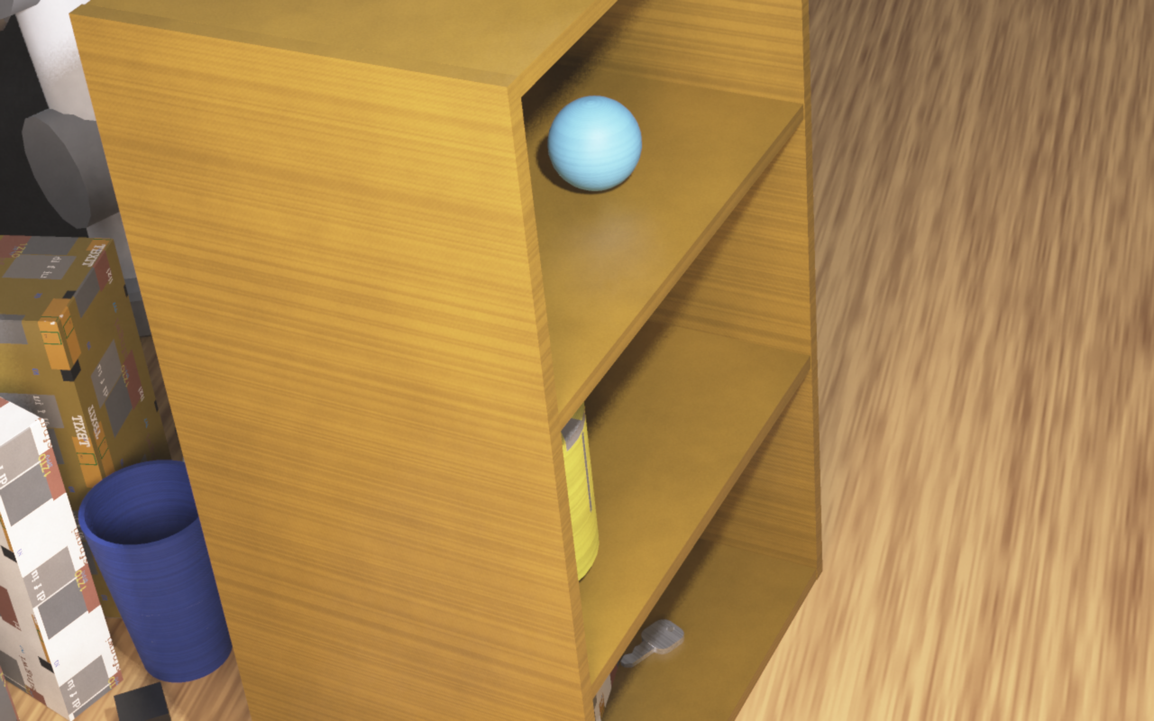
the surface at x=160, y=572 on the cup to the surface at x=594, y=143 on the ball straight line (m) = 0.33
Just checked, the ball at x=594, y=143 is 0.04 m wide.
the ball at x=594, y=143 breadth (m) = 0.04
